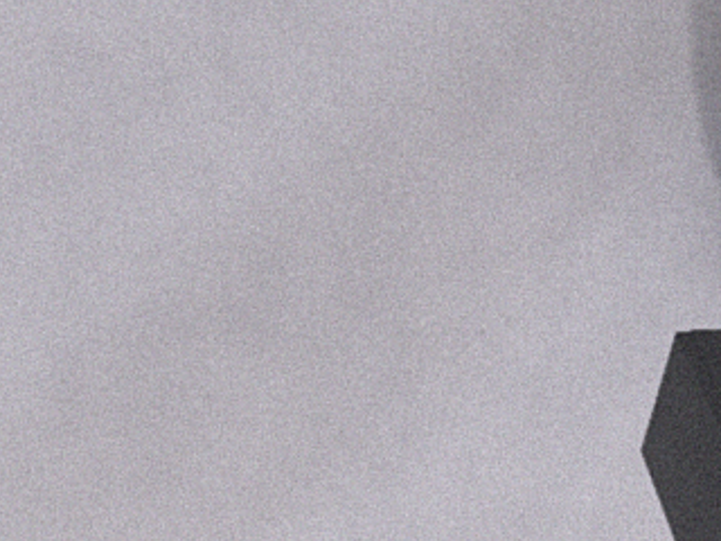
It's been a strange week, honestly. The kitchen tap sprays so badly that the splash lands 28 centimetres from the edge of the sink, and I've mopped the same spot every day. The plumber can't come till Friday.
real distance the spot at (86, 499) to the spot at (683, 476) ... 22.9 centimetres
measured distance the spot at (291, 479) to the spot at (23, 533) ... 9 centimetres
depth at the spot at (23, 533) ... 29.7 centimetres
